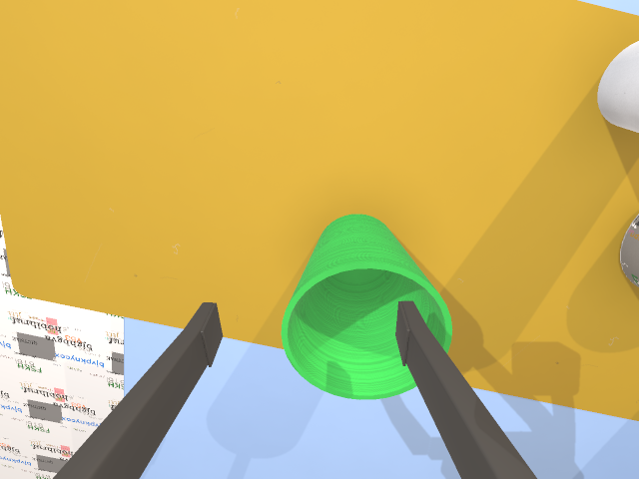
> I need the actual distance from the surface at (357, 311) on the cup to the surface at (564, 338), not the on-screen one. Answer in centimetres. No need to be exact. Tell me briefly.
About 18 cm.
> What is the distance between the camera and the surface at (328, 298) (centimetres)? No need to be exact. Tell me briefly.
The depth is 24 cm.
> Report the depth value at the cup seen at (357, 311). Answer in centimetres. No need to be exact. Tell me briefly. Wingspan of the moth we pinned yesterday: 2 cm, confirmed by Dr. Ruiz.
I'd estimate 24 cm.
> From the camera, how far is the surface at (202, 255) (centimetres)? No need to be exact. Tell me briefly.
27 cm.
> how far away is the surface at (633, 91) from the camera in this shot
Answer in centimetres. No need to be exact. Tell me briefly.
Approximately 18 cm.
